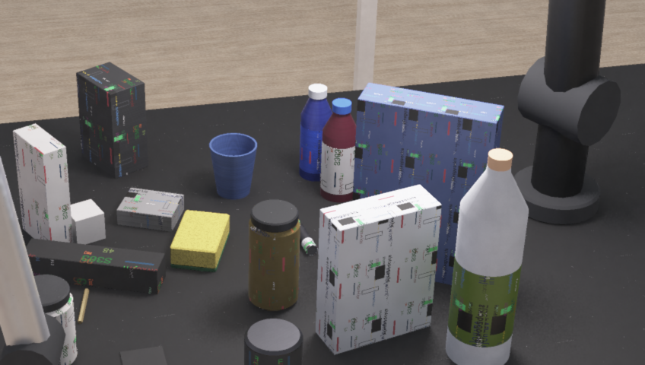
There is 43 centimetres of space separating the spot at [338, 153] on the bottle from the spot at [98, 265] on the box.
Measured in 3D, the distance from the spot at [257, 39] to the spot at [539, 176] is 225 centimetres.
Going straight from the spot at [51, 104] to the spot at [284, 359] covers 234 centimetres.
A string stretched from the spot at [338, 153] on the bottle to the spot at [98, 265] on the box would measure 43 centimetres.
